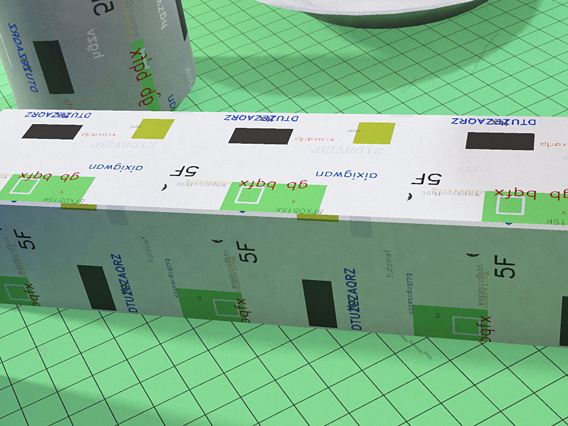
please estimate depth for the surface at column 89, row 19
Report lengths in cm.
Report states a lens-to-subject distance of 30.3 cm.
From what you told me, 30.3 cm.

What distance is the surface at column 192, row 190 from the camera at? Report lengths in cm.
23.9 cm.

